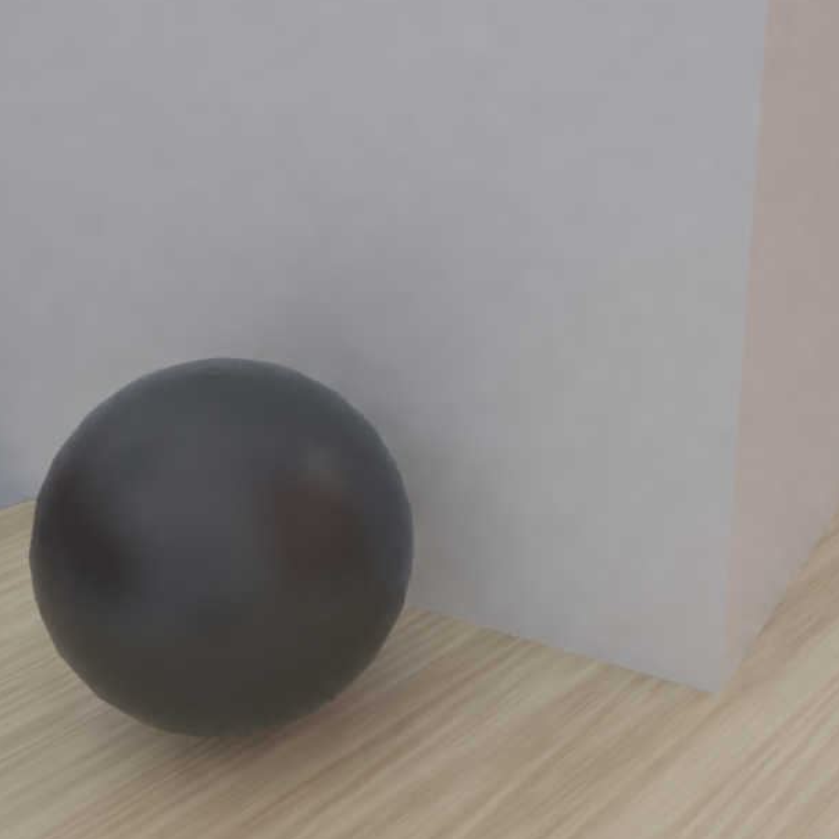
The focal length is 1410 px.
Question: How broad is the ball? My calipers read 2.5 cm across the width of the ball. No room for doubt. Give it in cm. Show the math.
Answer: Real span = 2.5 cm, as given
Answer: 2.5 cm
